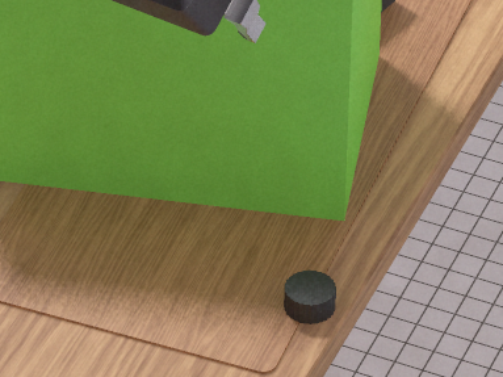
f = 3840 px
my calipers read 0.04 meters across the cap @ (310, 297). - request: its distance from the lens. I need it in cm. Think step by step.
Real size ≈ 4.0 cm (from the question)
Edges: (284, 297), (335, 297)
Apparent size = 335 − 284 = 51 px
Depth = focal length × real size / apparent size = 3840 × 4.0 / 51 = 301.2 cm
